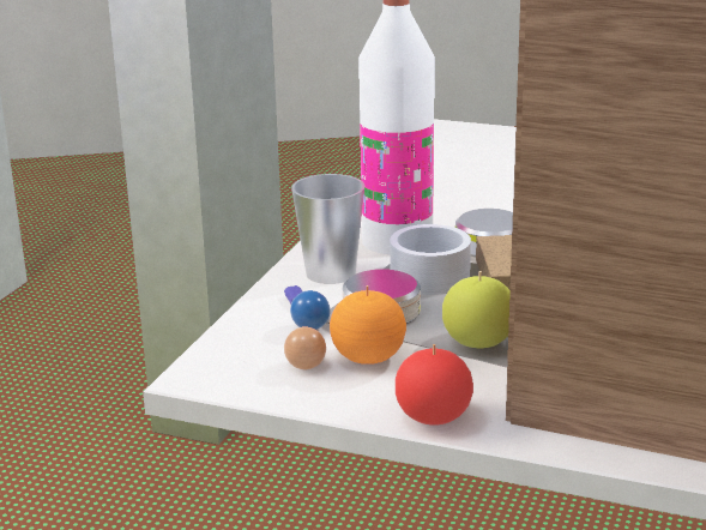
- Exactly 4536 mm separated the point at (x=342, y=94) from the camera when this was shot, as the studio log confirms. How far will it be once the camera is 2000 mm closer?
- 2536 mm.
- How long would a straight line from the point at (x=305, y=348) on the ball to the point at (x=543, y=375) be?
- 246 mm.
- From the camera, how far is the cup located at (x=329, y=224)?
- 1389 mm.
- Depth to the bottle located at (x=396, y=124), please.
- 1430 mm.
